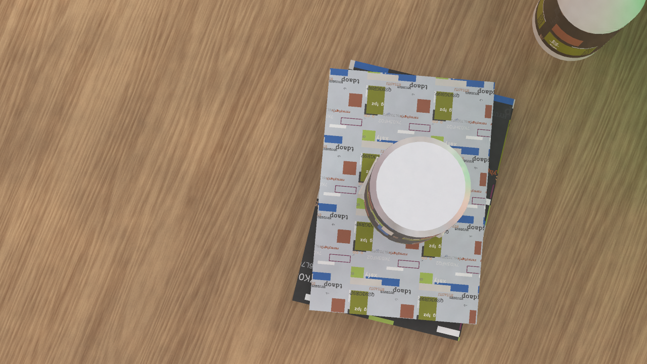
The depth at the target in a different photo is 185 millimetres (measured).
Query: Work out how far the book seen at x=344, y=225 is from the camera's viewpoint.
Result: 1071 millimetres.
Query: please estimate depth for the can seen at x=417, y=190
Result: 920 millimetres.
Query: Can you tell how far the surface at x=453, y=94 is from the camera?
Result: 1079 millimetres.
